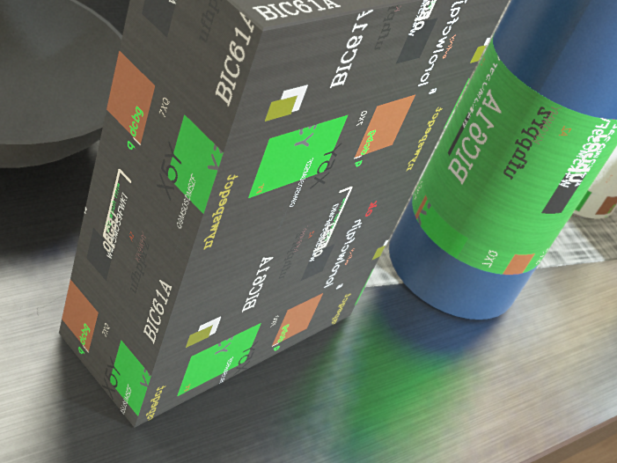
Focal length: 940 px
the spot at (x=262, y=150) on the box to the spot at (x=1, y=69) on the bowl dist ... 314 mm.
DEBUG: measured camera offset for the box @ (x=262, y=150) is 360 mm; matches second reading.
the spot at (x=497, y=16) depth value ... 421 mm.
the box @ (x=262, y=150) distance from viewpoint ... 360 mm.
